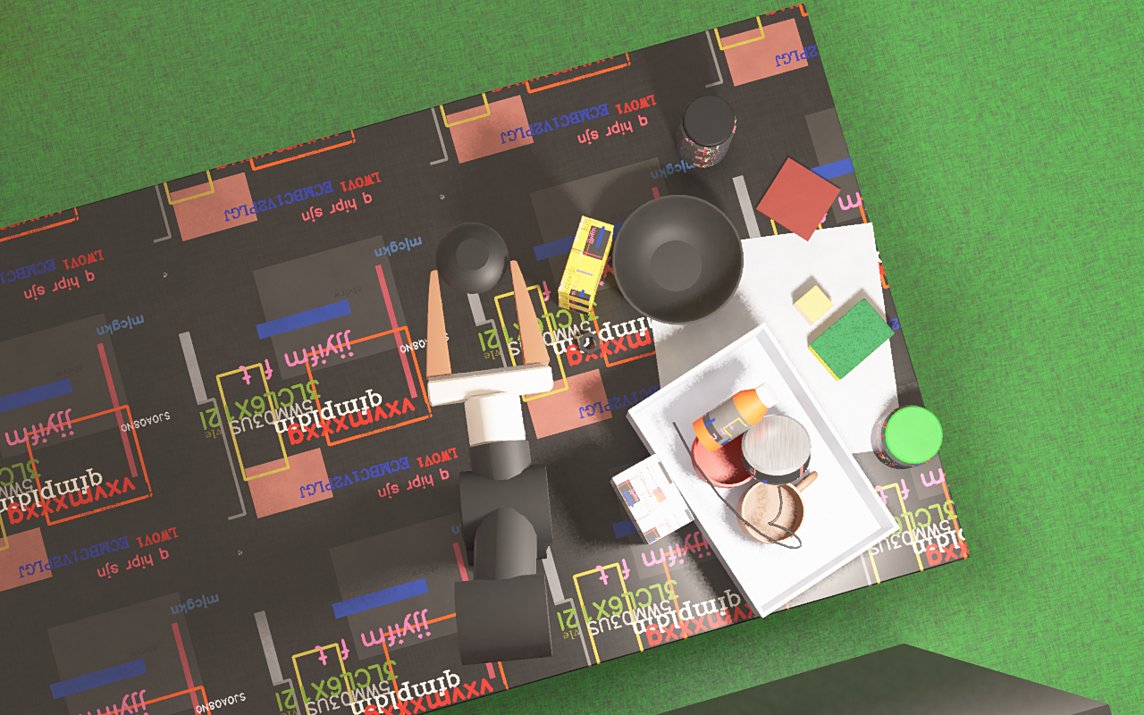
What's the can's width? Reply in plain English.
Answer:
The width across the can works out to 0.08 m.
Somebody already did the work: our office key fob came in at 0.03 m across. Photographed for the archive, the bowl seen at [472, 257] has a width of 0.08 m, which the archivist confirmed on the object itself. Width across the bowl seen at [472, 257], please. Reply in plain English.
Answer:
The true width of the bowl seen at [472, 257] is 0.08 m.
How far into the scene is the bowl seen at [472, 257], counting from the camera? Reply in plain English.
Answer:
The bowl seen at [472, 257] has a depth from the camera of 2.36 m.
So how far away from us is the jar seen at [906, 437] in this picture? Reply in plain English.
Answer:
The camera sees the jar seen at [906, 437] at a depth of 2.58 m.
